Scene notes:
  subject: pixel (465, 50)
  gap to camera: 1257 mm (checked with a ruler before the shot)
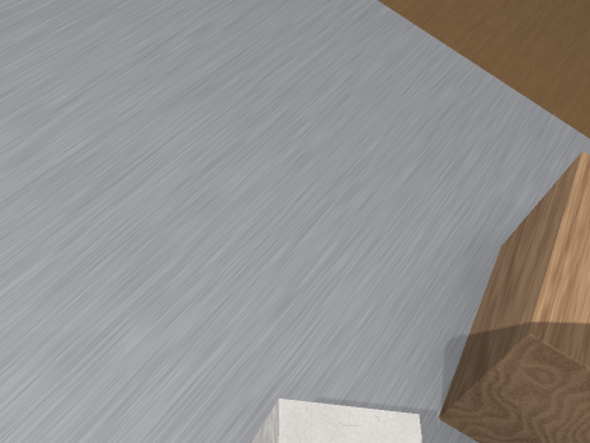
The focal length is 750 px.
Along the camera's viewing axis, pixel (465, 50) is 1257 mm out.
